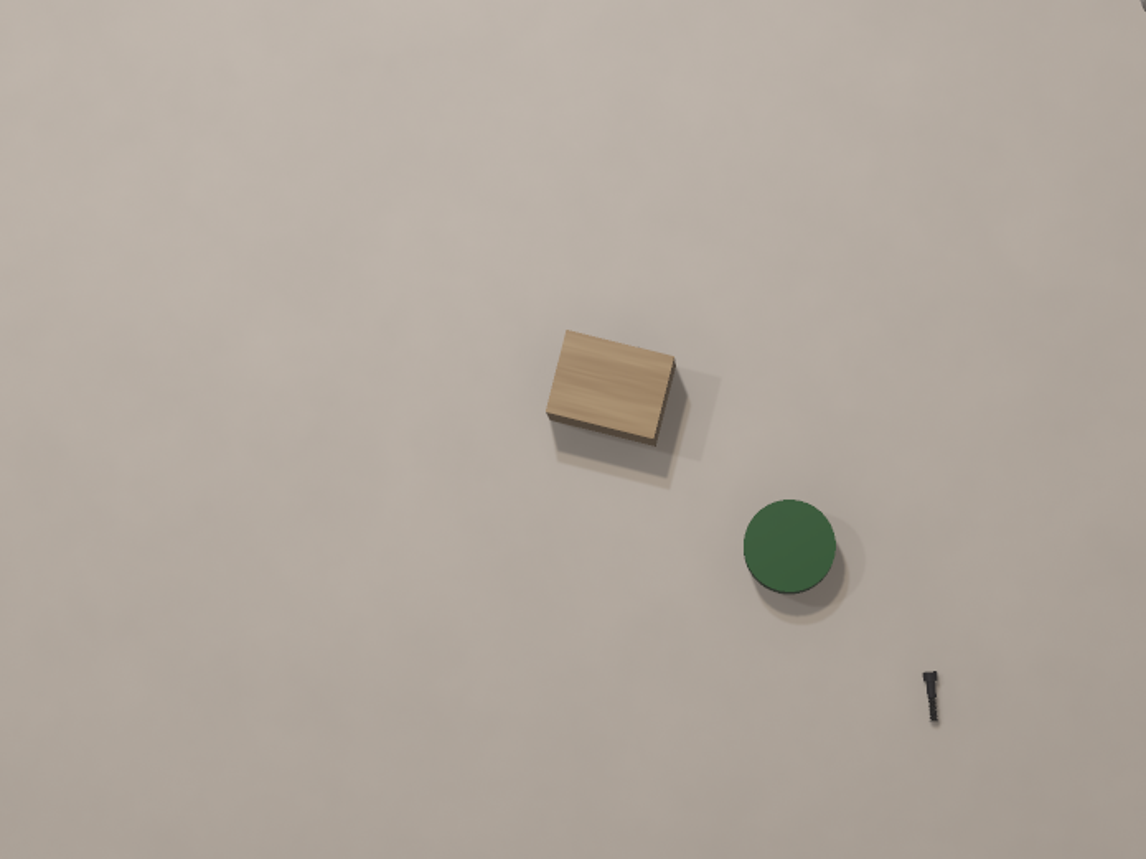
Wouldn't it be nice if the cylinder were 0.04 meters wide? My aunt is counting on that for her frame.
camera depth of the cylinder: 1.96 meters
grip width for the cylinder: 0.05 meters
